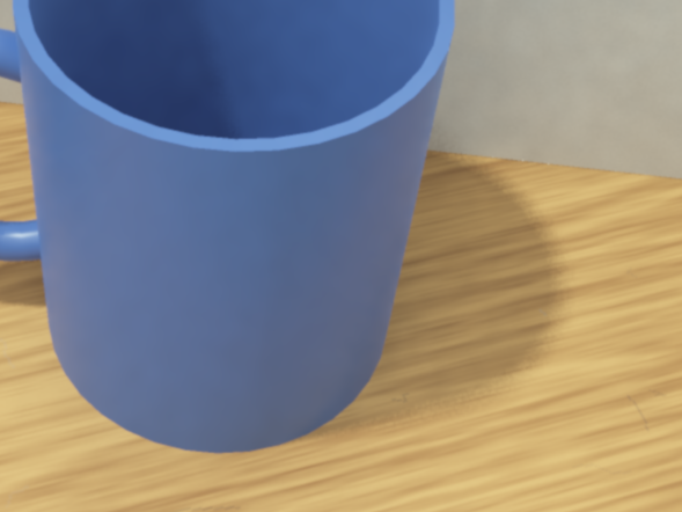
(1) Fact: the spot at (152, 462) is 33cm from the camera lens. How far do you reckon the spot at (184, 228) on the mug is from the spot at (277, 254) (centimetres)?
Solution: 2cm.
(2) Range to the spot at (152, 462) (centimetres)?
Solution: 33cm.
